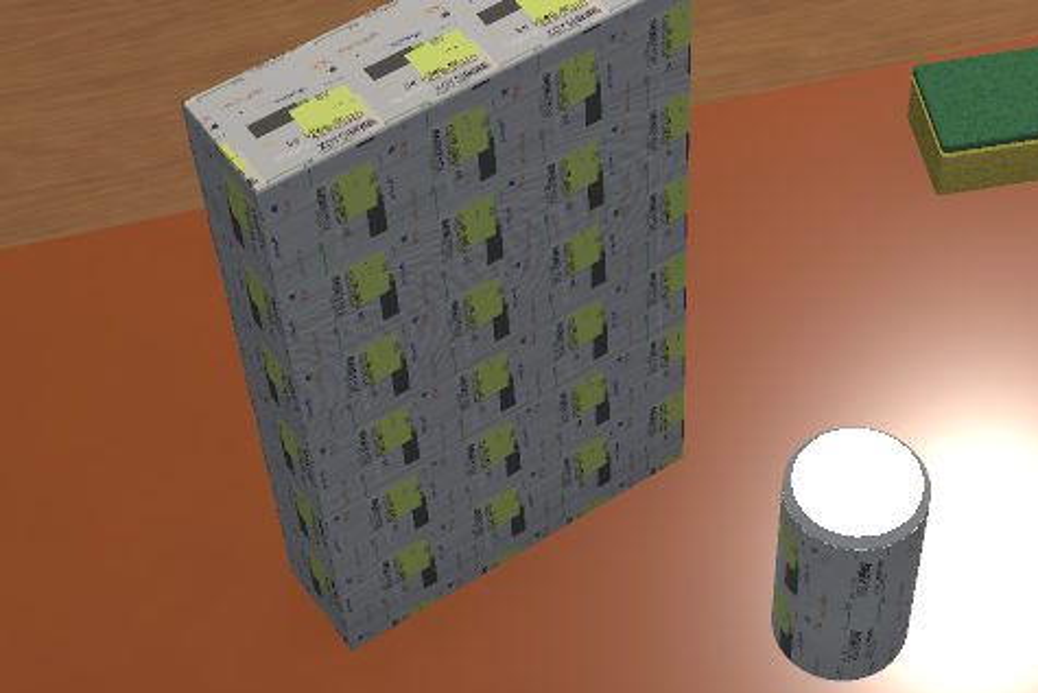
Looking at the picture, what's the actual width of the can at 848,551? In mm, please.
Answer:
62 millimetres
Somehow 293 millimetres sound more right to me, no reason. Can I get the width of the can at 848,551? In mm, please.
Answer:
62 millimetres
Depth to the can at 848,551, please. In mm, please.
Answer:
1014 millimetres
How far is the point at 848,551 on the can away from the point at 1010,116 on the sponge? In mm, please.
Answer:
357 millimetres
